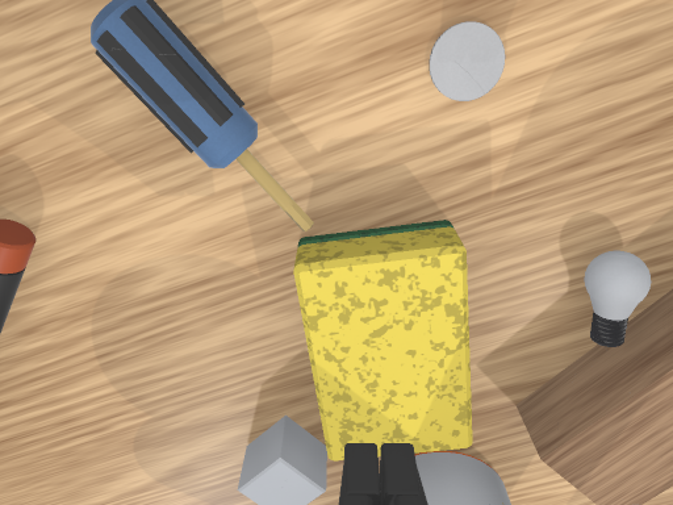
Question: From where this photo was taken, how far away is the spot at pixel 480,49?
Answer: It's 162 millimeters away.

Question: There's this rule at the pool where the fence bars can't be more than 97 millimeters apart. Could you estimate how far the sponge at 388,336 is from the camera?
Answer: 178 millimeters.

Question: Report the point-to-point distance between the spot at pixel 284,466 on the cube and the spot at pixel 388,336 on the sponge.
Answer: It comes to 72 millimeters.

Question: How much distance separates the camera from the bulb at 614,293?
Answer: Around 178 millimeters.

